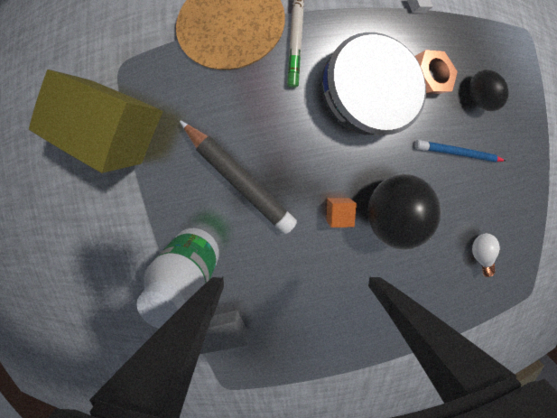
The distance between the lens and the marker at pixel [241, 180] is 21 cm.
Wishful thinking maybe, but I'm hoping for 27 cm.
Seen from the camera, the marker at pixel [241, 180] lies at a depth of 21 cm.
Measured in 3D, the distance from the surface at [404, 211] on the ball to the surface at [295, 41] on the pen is 16 cm.
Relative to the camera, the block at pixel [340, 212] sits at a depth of 22 cm.
